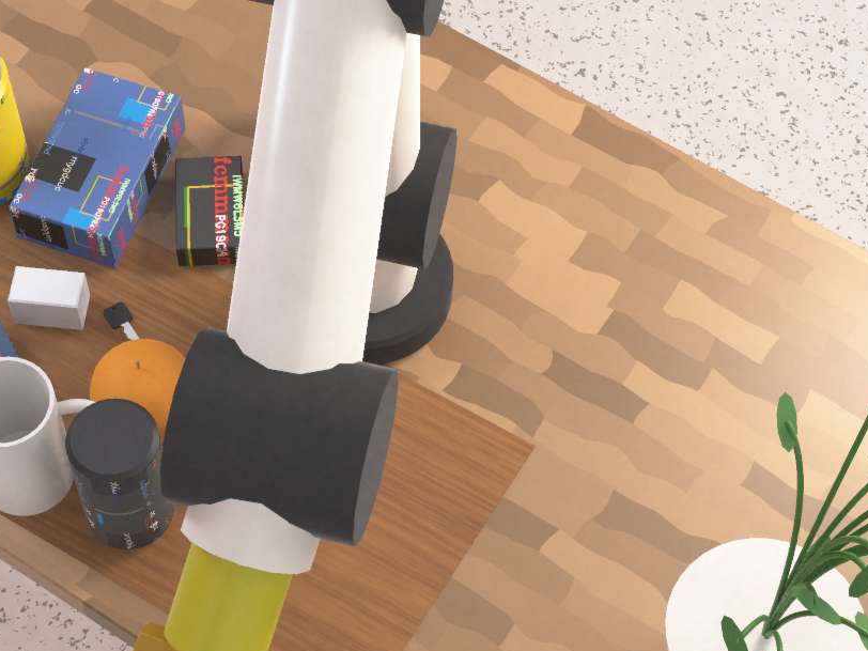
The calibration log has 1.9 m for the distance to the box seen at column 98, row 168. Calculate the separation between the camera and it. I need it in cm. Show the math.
Distance from the camera ≈ 190.0 cm (your figure)
No estimate is needed, so the answer is 190.0 cm.
